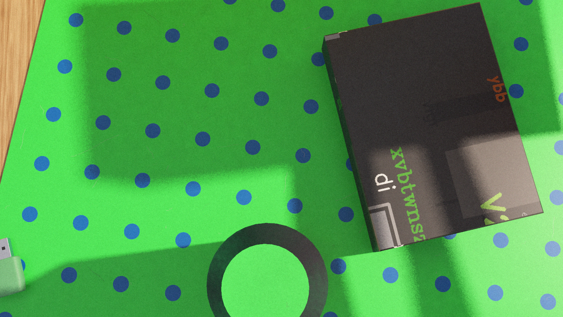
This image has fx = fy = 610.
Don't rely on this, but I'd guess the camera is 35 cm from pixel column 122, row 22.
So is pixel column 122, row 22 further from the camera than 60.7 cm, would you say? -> No.
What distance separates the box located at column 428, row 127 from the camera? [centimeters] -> 35.6 cm.
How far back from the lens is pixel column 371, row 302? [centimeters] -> 36.2 cm.
